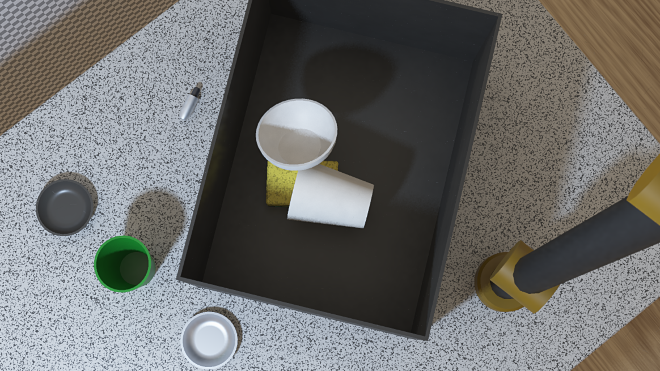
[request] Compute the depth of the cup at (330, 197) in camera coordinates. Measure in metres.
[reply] 1.35 m.
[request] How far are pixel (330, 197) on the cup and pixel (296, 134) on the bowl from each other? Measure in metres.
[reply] 0.1 m.
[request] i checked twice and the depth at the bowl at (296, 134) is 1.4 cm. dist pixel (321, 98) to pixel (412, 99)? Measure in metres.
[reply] 0.13 m.
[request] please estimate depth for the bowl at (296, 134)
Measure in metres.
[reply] 1.4 cm can't be right. It looks like about 1.38 m.
